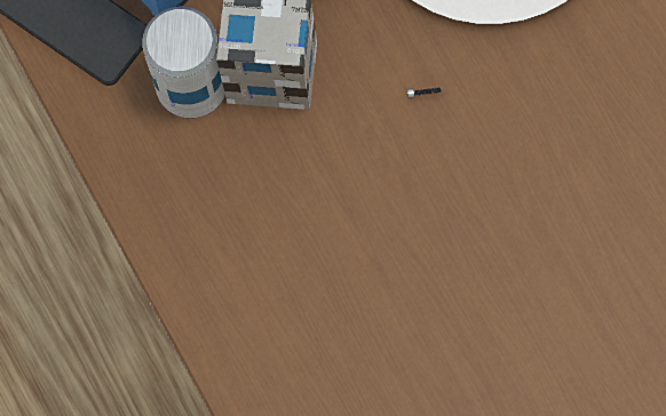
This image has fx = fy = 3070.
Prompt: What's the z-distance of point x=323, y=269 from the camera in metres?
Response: 2.76 metres

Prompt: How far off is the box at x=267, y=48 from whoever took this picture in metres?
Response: 2.69 metres

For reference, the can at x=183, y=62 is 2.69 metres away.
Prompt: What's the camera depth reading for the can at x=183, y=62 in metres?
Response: 2.69 metres

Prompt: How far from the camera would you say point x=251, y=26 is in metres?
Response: 2.7 metres

